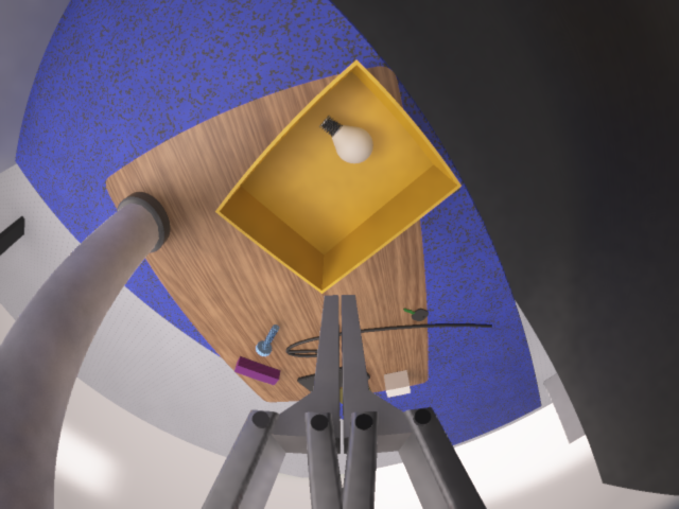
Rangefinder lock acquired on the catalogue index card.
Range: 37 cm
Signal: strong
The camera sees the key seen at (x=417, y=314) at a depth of 42 cm.
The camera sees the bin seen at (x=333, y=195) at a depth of 30 cm.
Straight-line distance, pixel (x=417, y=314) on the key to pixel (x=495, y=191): 43 cm.
